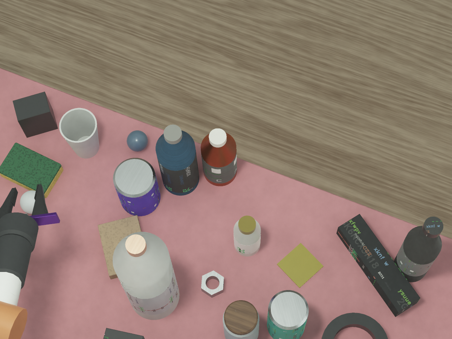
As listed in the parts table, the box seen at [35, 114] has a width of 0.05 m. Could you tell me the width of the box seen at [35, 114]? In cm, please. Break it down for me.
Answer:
Real size ~ 5.0 cm (from the question)
There's nothing to calculate: the width is 5.0 cm.
